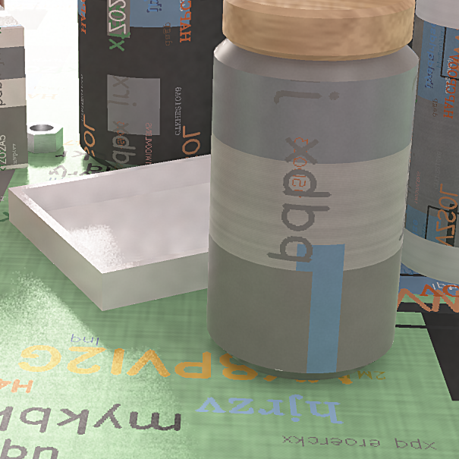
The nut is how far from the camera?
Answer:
approx. 0.59 metres
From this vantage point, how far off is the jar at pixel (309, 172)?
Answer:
approx. 0.352 metres
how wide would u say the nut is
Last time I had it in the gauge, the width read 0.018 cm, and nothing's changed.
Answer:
0.018 cm can't be right. It looks like about 0.018 metres.
